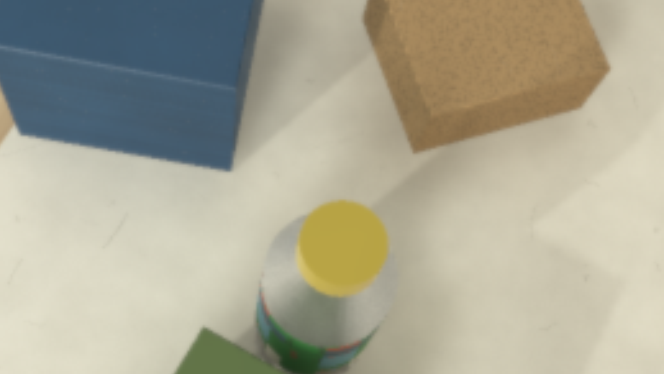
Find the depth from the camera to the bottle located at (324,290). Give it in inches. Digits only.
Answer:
13.6
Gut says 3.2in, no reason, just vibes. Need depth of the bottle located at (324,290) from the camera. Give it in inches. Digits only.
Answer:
13.6
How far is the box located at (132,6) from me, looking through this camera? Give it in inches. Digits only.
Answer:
15.9
